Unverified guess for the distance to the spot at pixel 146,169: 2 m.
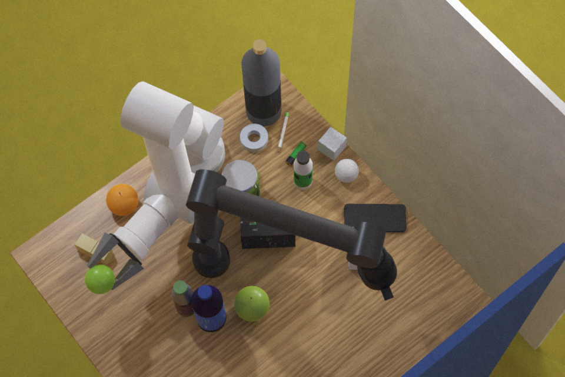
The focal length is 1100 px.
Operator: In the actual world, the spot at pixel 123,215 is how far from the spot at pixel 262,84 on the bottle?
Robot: approximately 0.45 m
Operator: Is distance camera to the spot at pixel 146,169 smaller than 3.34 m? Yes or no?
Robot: yes
